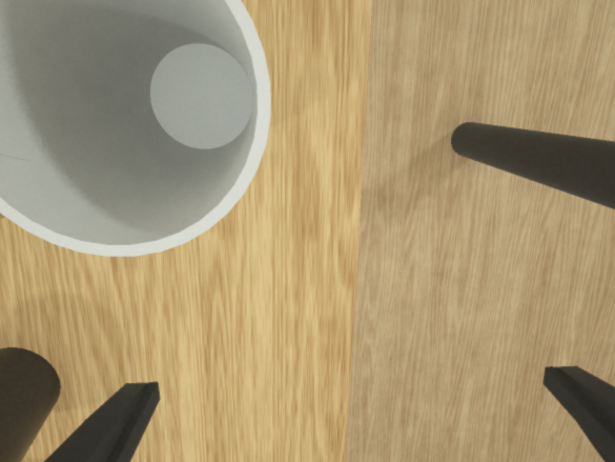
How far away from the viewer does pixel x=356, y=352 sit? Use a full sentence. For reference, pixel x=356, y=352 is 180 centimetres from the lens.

Pixel x=356, y=352 has a depth from the camera of 180 centimetres.

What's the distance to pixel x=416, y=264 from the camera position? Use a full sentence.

The distance between the lens and pixel x=416, y=264 is 169 centimetres.

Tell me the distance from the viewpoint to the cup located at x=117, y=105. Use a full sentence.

The range from the camera to the cup located at x=117, y=105 is 24 centimetres.

